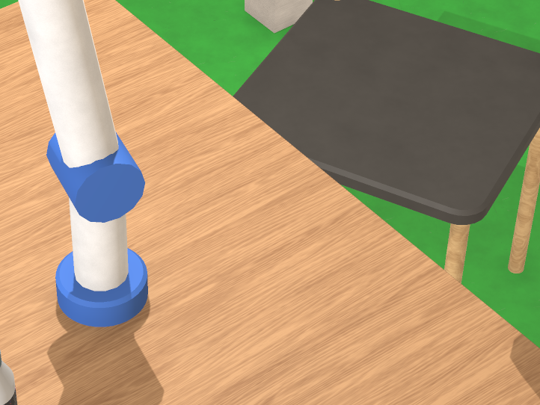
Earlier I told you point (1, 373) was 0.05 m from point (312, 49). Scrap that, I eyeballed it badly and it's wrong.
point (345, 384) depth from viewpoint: 1.57 m
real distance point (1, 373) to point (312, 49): 1.28 m
